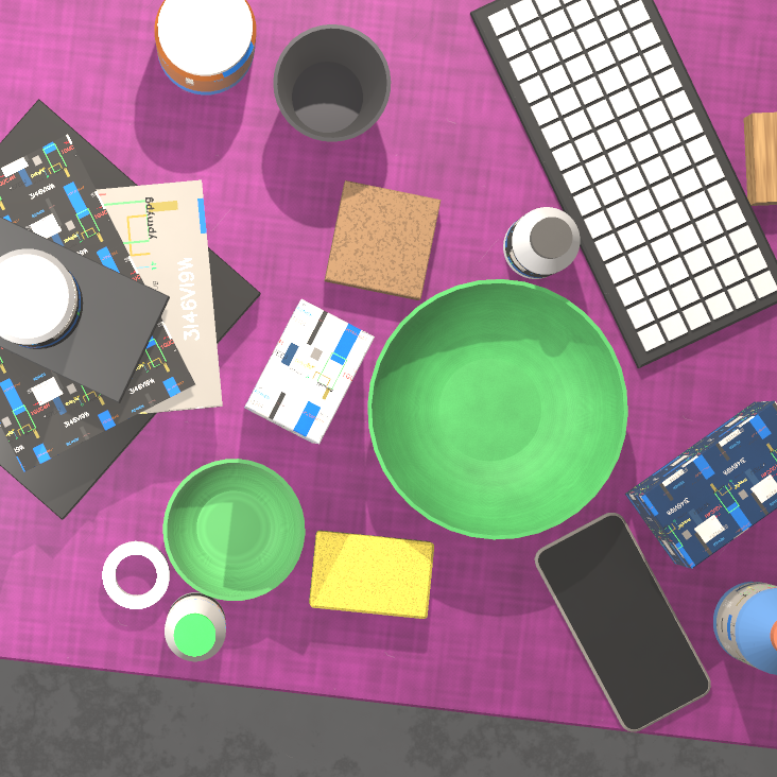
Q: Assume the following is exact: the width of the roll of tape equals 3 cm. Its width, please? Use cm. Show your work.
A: Actual span ≈ 3.0 cm (given)
There's nothing to calculate: the width is 3.0 cm.
